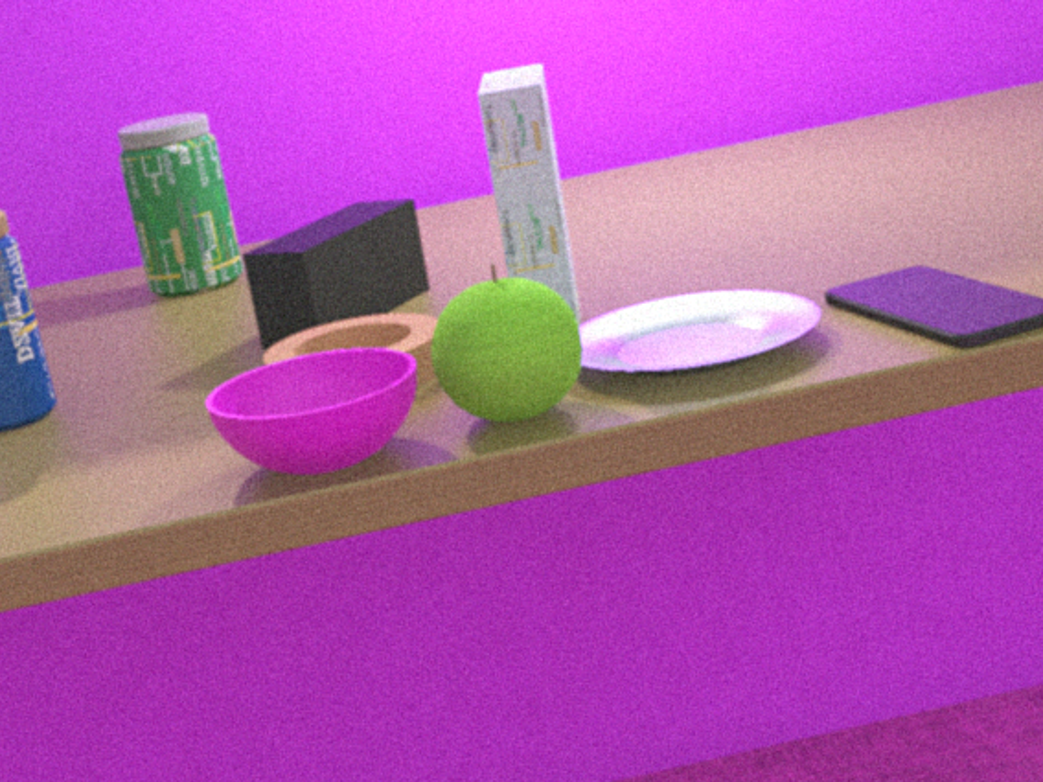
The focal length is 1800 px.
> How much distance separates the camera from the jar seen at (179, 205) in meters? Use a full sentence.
The jar seen at (179, 205) is at a depth of 1.439 metres.
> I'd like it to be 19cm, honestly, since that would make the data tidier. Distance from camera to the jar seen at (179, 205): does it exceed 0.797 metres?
Yes
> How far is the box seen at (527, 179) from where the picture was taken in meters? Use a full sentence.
Measured from the camera, the box seen at (527, 179) is 1.09 metres away.
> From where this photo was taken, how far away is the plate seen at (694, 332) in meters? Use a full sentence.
The camera depth at the plate seen at (694, 332) is 1.09 metres.
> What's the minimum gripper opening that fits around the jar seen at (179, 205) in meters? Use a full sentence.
The true width of the jar seen at (179, 205) is 0.077 metres.
